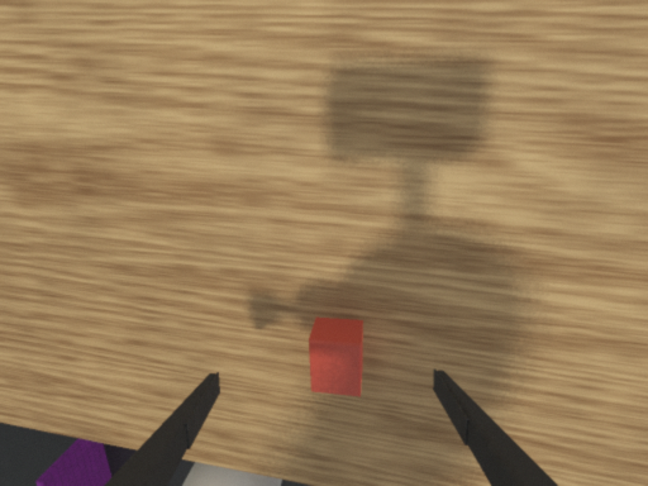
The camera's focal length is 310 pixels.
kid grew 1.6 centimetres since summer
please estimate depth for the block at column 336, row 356 18.5 centimetres
